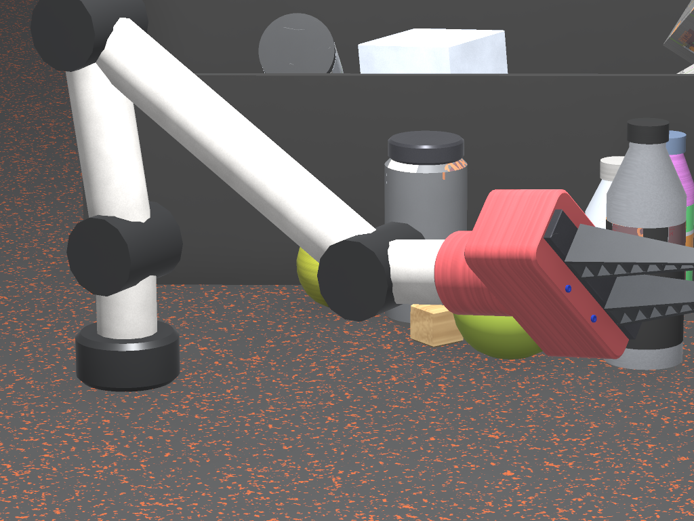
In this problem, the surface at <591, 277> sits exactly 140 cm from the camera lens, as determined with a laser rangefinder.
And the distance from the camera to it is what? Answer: 140 cm
